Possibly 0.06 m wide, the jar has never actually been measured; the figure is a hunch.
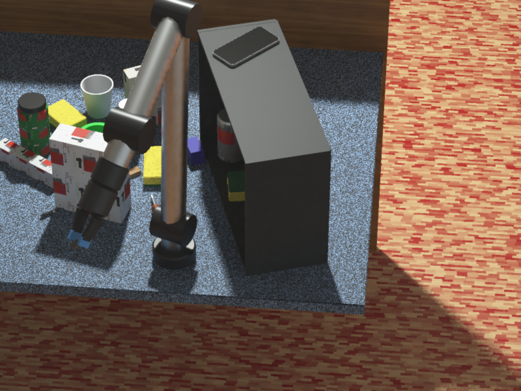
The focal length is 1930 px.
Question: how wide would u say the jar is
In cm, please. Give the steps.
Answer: Distance from the camera ≈ 454.0 cm
Endpoints: (19, 126), (49, 123)
Size in pixels = √((49 − 19)² + (126 − 123)²) = 30 px
Physical size = distance from the camera × size in pixels ÷ focal length = 454.0 × 30 ÷ 1930 = 7.1 cm
